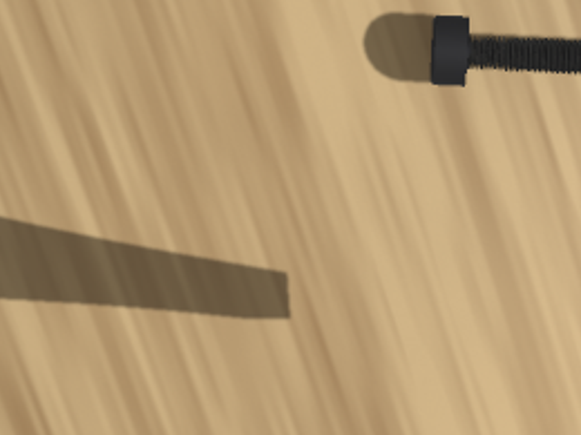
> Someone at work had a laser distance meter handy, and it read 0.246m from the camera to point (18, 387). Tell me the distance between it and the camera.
0.246m
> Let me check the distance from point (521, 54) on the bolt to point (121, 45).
0.091m
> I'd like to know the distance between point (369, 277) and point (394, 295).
0.007m
